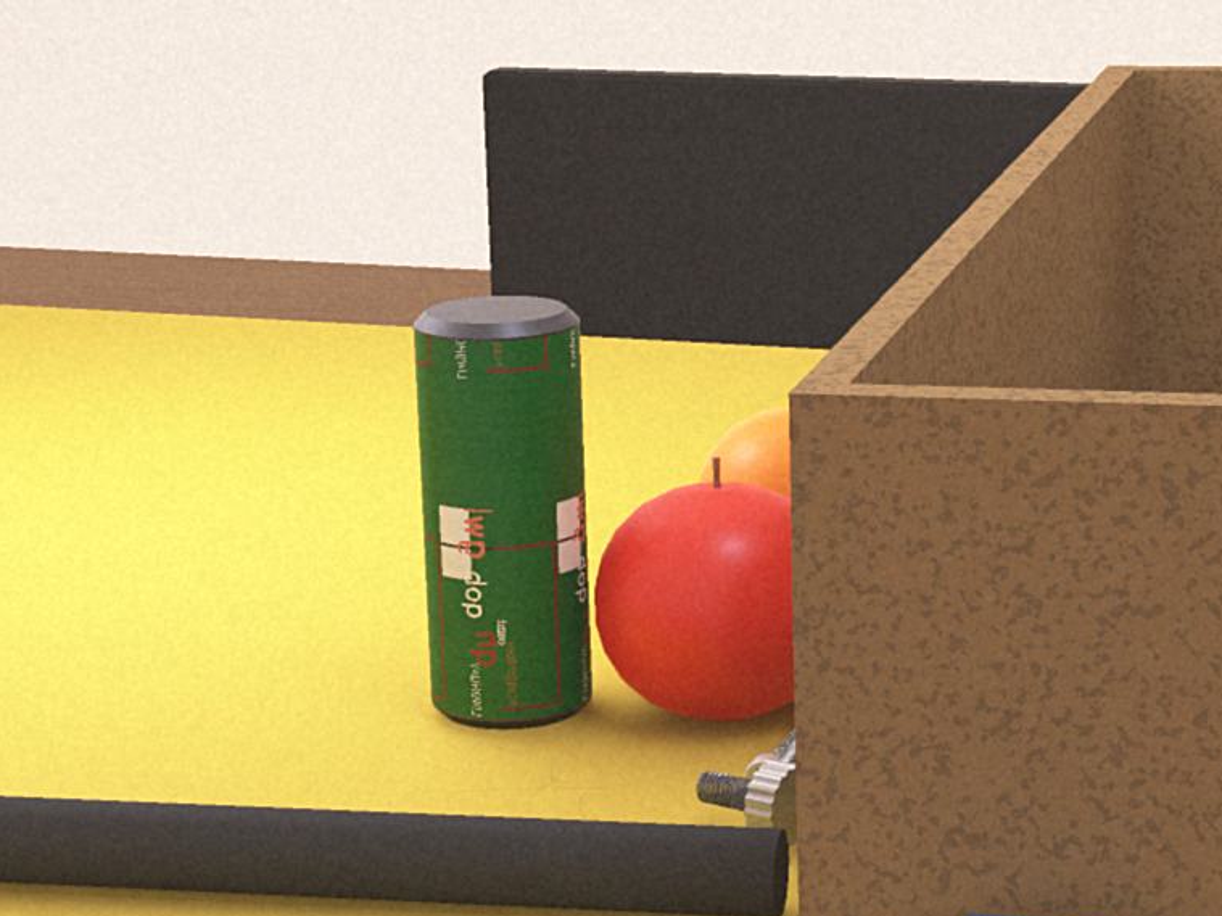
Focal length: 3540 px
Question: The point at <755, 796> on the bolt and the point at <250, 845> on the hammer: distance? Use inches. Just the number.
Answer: 5.8

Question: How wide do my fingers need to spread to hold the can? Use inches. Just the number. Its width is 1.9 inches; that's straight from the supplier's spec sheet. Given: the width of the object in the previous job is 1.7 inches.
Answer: 1.9

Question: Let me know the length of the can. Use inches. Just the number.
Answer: 5.1

